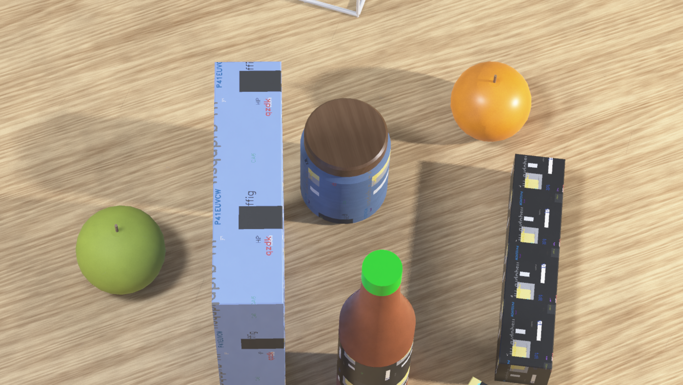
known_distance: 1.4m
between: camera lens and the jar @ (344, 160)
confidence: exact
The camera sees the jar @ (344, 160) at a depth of 1.4m.
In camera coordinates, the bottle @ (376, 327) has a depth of 1.3m.
